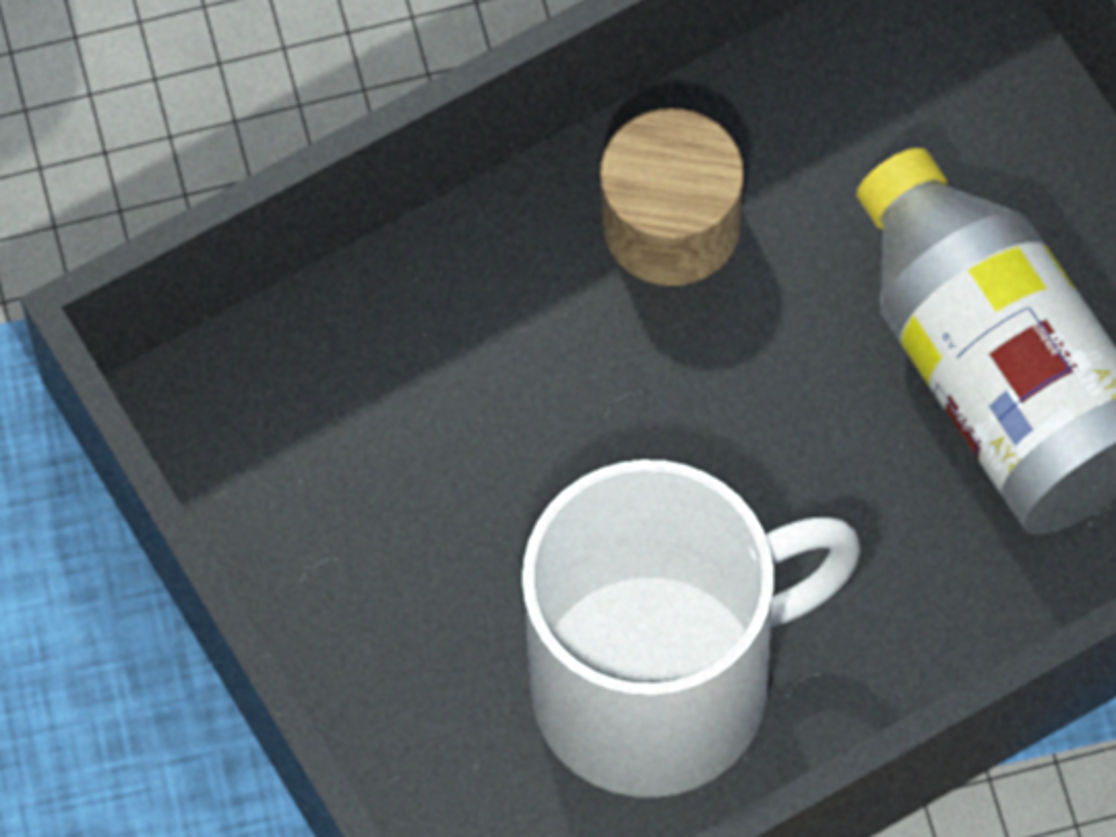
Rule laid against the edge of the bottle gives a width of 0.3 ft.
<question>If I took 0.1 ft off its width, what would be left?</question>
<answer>0.2 ft</answer>
